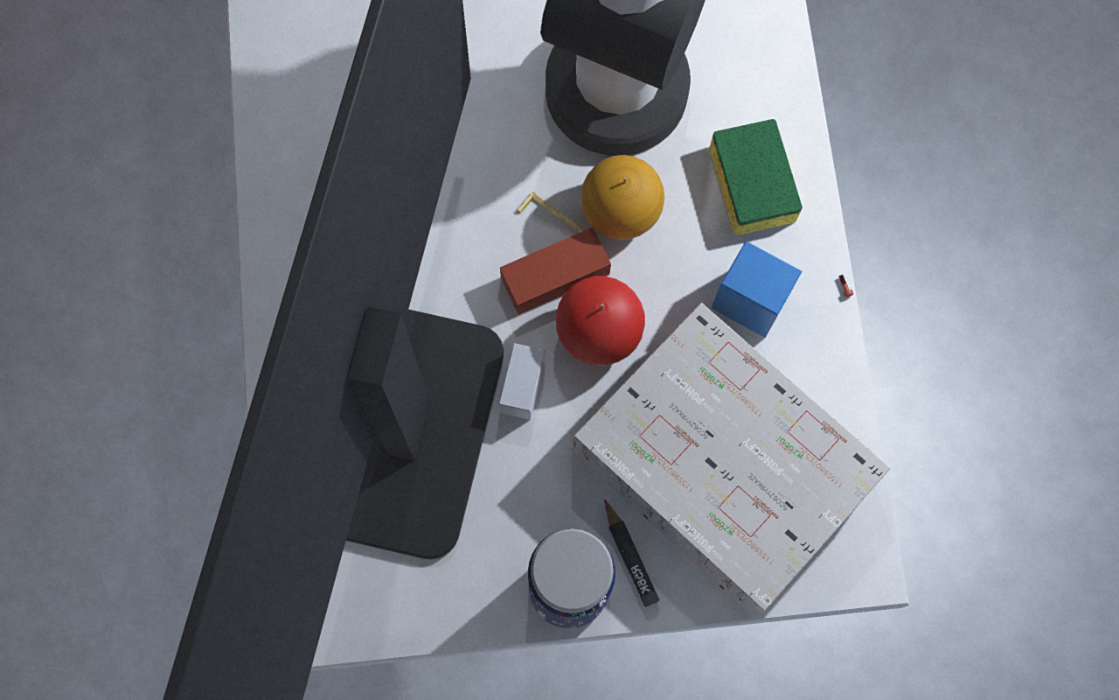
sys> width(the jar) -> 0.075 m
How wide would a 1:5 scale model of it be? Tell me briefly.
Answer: That would be 0.015 m.
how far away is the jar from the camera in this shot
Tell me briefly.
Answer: 1.209 m.
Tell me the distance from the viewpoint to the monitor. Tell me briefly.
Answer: 1.093 m.
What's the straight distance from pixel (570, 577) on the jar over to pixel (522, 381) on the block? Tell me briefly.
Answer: It comes to 0.236 m.
